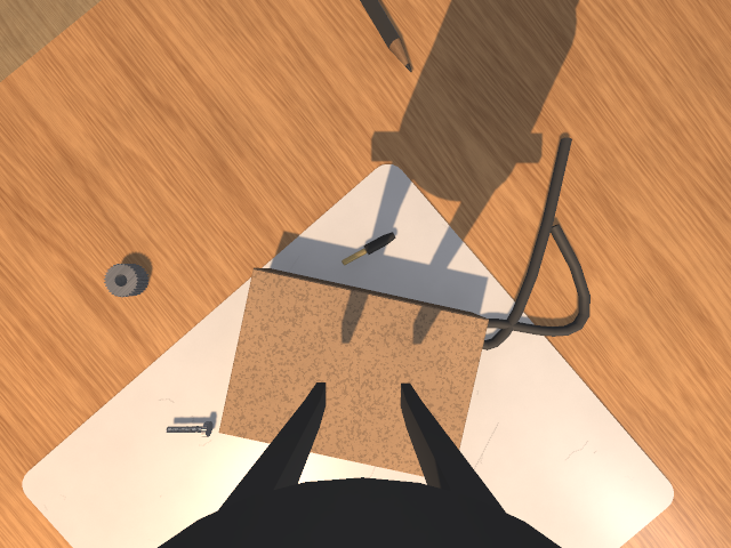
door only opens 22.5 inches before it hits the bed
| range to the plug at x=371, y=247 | 7.7 inches |
